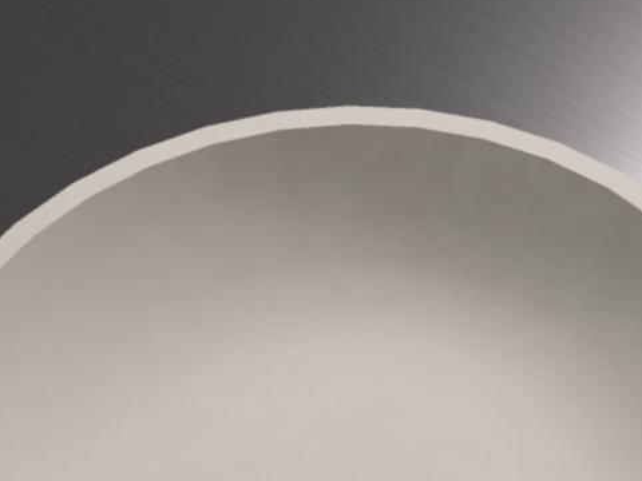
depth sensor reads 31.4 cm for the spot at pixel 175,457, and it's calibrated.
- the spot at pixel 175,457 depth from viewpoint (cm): 31.4
